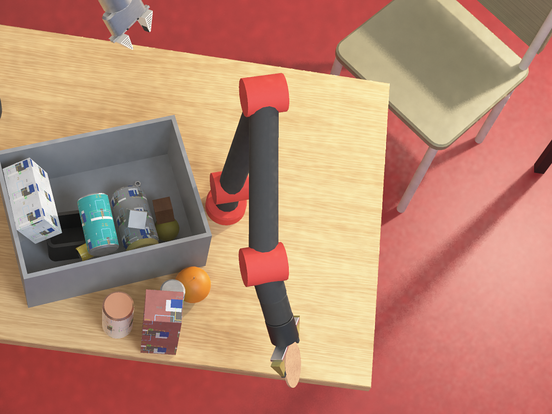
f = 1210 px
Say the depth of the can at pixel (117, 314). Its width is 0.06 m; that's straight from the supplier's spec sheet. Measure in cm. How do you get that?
Actual size ≈ 6.0 cm (given)
Endpoints: (102, 314), (133, 314)
Apparent size = 133 - 102 = 31 px
Depth = focal length * actual size / apparent size = 1210 * 6.0 / 31 = 234.2 cm
